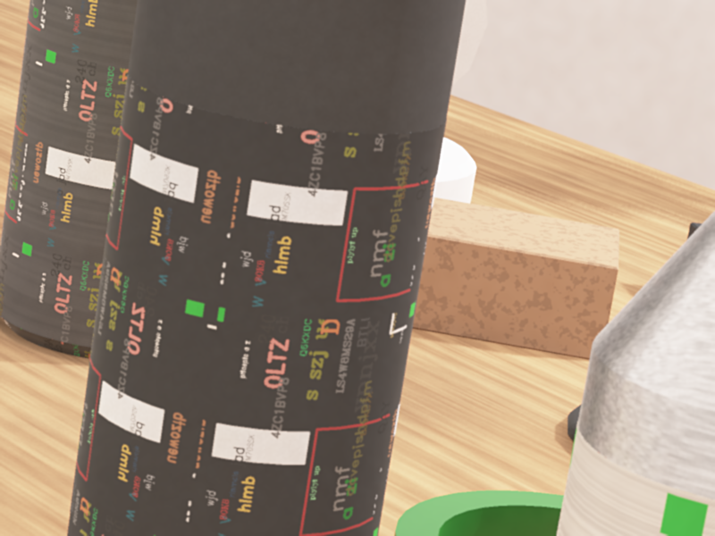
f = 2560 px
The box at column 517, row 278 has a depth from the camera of 96.6 centimetres.
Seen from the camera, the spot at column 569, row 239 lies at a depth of 99.2 centimetres.
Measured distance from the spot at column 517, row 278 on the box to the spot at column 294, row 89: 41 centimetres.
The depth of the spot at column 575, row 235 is 100.2 centimetres.
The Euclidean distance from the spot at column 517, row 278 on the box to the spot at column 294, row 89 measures 41 centimetres.
